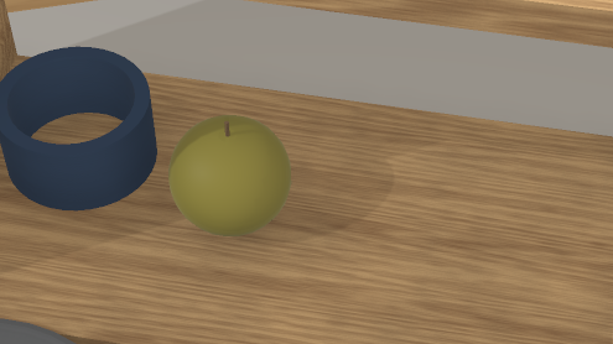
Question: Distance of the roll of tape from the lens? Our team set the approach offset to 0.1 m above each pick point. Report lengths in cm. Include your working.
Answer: Real size: about 9.0 cm
Opposite edges: (2, 147), (151, 109)
Apparent size = sqrt((151 - 2)^2 + (147 - 109)^2) = 154 px
Focal length: about 1250 px
Depth = focal length * real size / apparent size = 1250 * 9.0 / 154 = 73.1 cm
